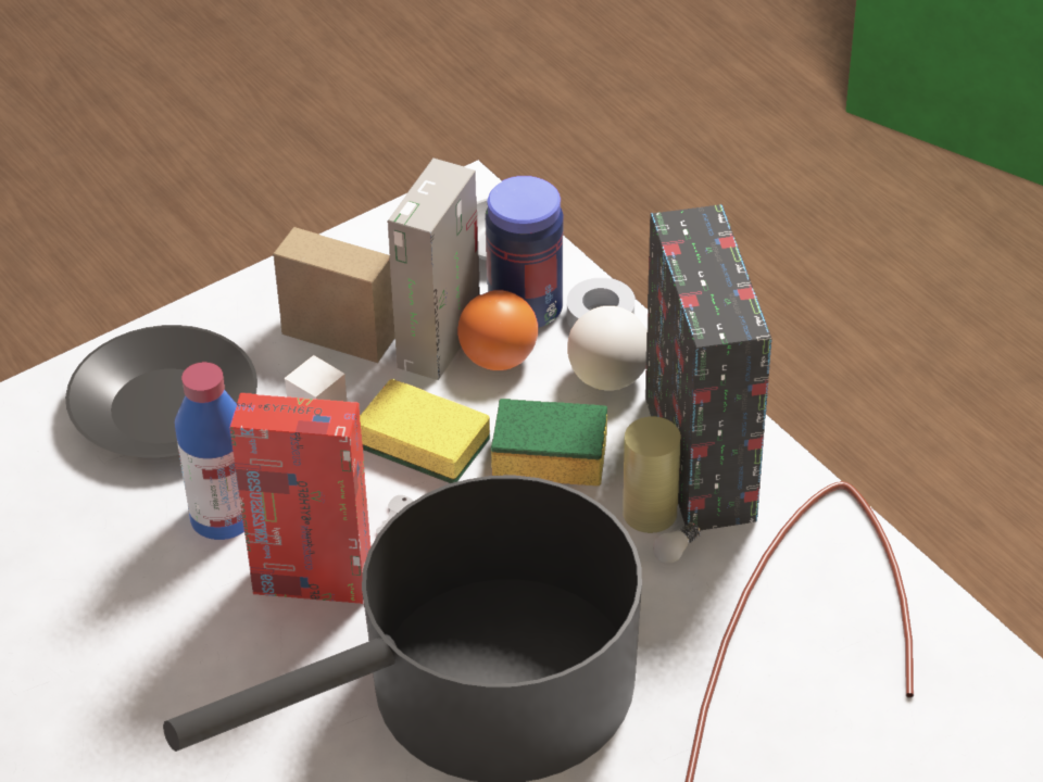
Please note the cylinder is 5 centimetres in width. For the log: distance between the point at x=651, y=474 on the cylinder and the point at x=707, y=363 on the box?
roughly 15 centimetres
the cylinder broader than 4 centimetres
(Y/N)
Y
